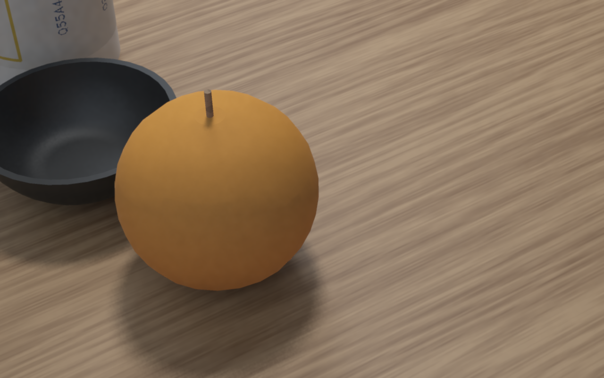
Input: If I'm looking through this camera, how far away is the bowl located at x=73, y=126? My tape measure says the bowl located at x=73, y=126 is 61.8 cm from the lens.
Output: 61.8 cm
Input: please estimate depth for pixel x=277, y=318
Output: Approximately 51.3 cm
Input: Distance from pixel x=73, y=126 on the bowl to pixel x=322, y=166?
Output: Approximately 15 cm
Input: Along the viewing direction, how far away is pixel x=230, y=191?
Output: Approximately 46.7 cm
